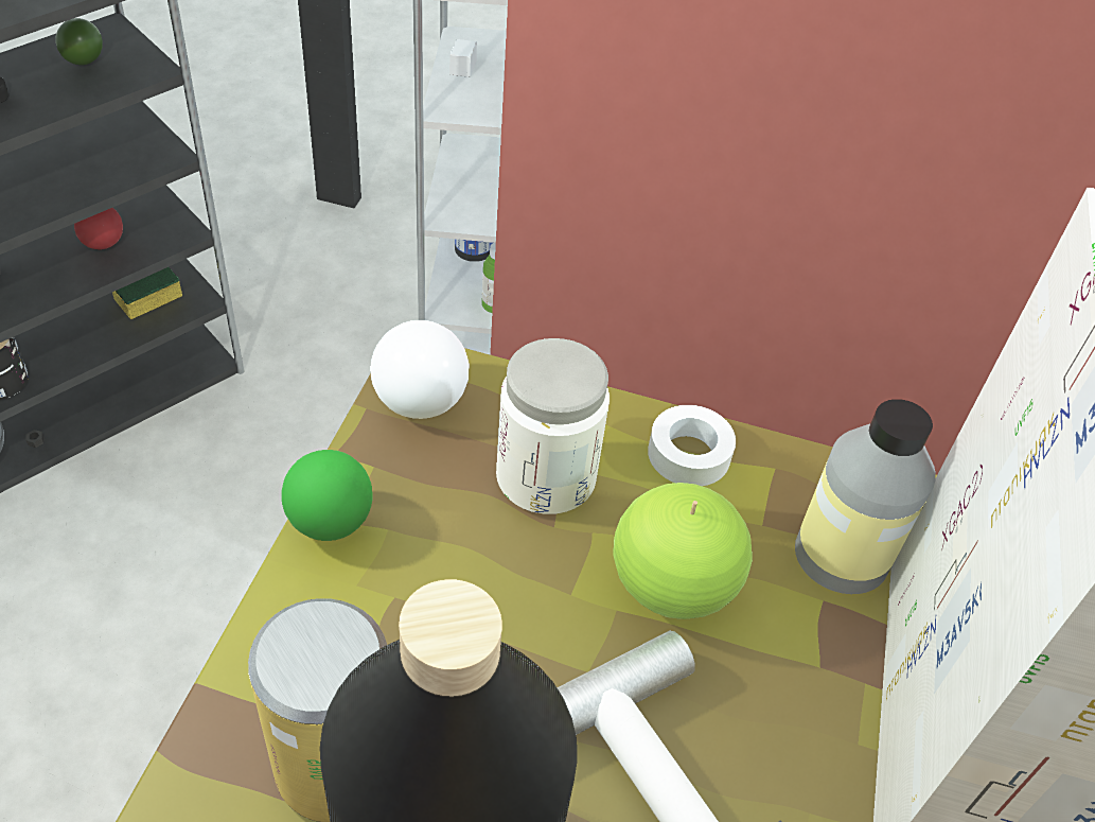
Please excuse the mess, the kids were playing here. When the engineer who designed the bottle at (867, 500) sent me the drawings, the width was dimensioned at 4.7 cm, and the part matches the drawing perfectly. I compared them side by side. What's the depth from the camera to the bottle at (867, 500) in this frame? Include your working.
True size = 4.7 cm (as stated)
Edge pixels: (822, 472), (916, 519)
Size in the image = √((916 − 822)² + (519 − 472)²) = 105 px
Focal length ≈ 1160 px
Depth = focal length × true size / size in the image = 1160 × 4.7 / 105 = 51.9 cm
